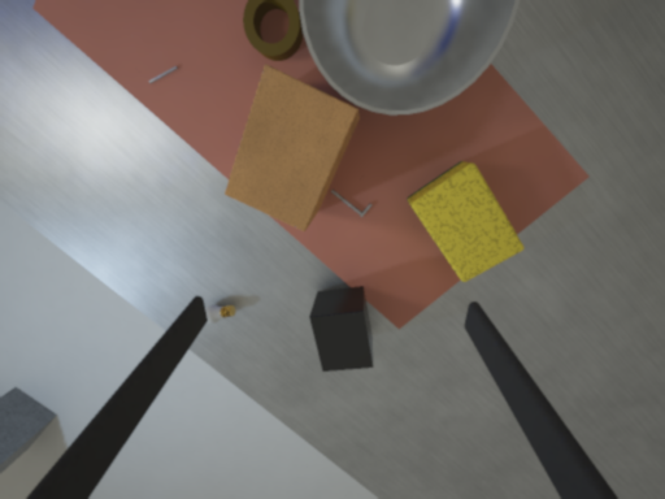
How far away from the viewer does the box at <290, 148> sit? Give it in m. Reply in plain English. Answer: In camera coordinates, the box at <290, 148> has a depth of 0.24 m.
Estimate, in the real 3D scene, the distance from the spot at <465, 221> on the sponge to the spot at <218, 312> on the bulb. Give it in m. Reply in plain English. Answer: Straight-line distance, the spot at <465, 221> on the sponge to the spot at <218, 312> on the bulb: 0.3 m.
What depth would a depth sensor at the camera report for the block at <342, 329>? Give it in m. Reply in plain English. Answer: The distance from the camera to the block at <342, 329> is 0.31 m.
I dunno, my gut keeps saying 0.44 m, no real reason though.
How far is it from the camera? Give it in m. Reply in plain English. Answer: The block at <342, 329> is at a depth of 0.31 m.
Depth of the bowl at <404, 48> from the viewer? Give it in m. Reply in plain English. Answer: Relative to the camera, the bowl at <404, 48> sits at a depth of 0.27 m.
